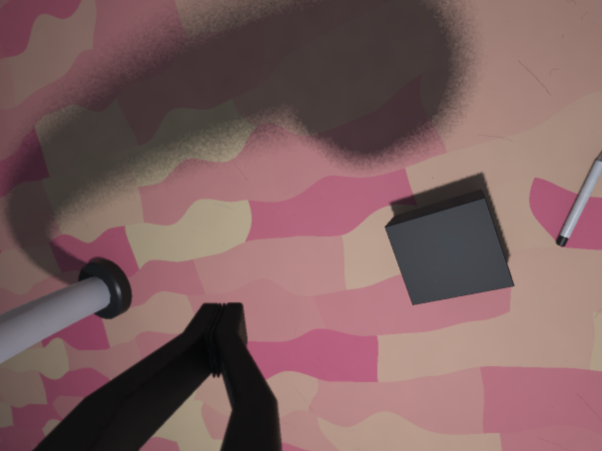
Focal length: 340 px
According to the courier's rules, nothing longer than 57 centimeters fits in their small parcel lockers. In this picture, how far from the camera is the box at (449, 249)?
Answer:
27.1 centimeters.
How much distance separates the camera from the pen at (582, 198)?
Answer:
25.9 centimeters.
